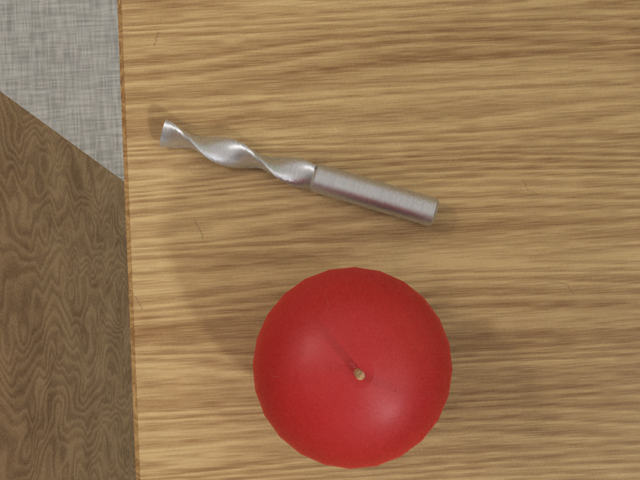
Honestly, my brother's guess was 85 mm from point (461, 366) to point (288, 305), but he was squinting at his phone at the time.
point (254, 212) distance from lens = 306 mm
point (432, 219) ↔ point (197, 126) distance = 92 mm
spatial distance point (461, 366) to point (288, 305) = 78 mm
